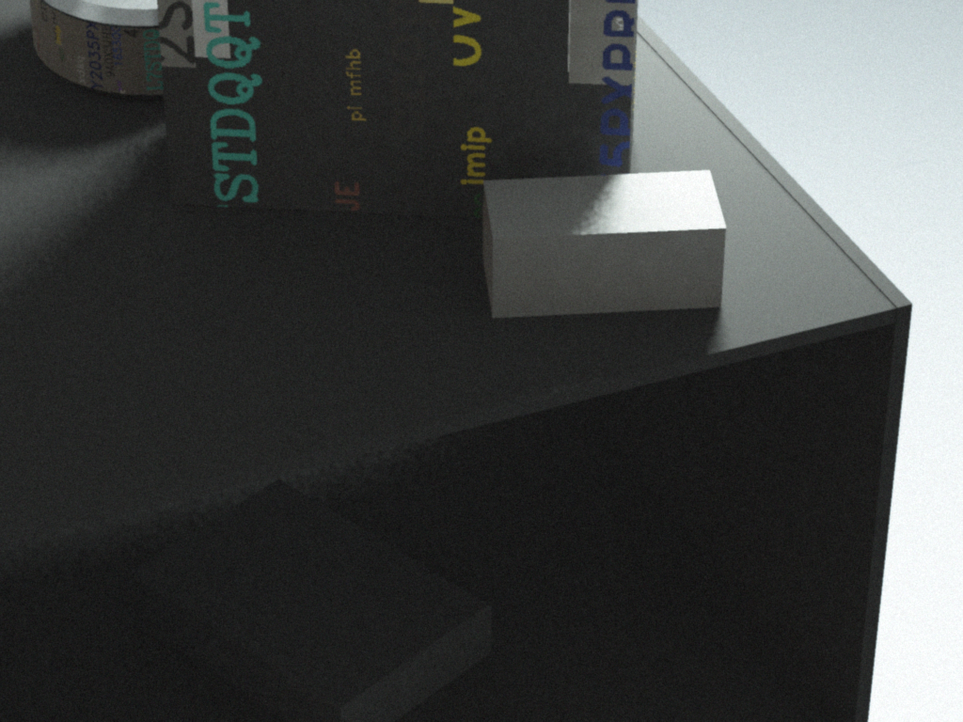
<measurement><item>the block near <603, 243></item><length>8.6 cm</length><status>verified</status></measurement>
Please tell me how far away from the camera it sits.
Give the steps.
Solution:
Physical size ≈ 8.6 cm (your figure)
Edge pixels: (484, 249), (724, 238)
Apparent size = √((724 - 484)² + (249 - 238)²) = 240 px
Focal length ≈ 2950 px
Depth = focal length · physical size / apparent size = 2950 · 8.6 / 240 = 105.7 cm
